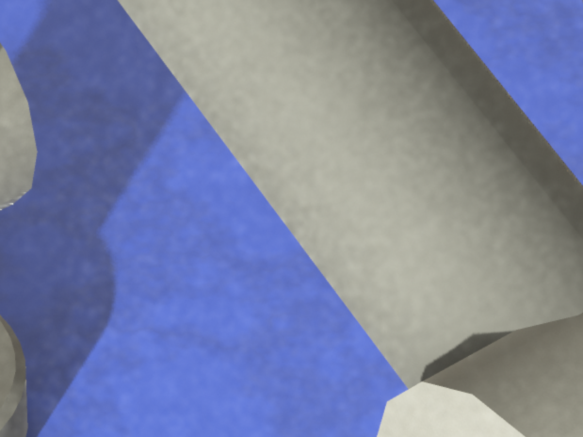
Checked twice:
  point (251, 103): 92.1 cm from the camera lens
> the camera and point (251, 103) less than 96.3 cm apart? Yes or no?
yes
